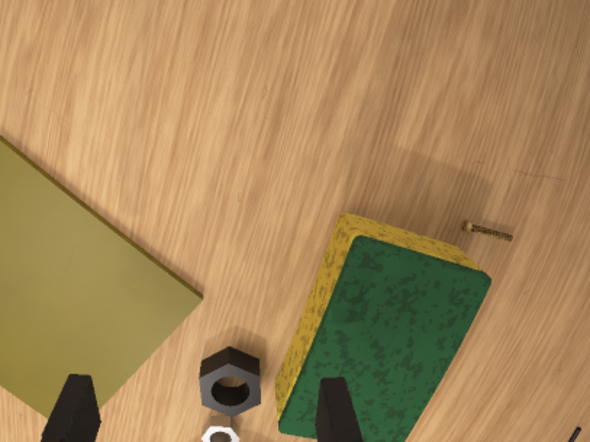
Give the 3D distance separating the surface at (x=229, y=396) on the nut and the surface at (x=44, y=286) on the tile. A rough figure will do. Approximately 9 cm.
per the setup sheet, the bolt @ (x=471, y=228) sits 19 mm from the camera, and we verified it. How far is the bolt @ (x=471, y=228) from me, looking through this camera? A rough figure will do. Roughly 19 cm. The 19 mm figure must have the wrong number or unit.
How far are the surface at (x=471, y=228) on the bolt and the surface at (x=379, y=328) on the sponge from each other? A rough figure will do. Around 6 cm.
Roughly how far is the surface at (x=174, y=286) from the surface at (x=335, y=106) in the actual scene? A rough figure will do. Estimated: 9 cm.
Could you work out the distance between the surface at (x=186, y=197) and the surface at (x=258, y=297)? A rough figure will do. Roughly 5 cm.
